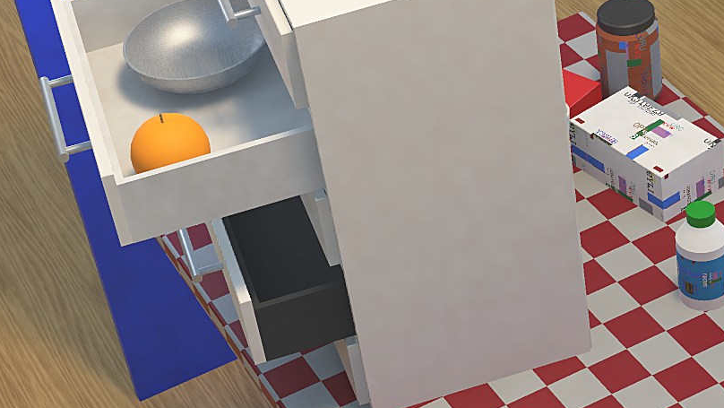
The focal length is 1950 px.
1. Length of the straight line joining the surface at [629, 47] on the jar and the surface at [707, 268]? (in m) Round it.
0.4 m
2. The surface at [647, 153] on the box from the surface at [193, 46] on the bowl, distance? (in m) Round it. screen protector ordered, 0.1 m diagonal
0.5 m
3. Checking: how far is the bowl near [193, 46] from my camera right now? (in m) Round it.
2.1 m
